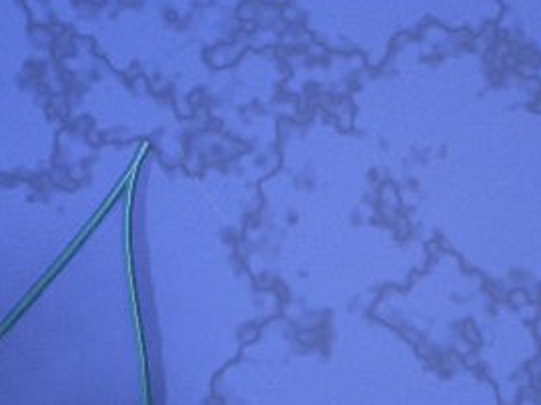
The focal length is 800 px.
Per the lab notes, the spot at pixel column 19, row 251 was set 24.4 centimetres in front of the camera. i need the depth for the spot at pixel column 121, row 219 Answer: ~24.7 centimetres
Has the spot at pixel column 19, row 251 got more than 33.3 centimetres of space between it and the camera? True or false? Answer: false
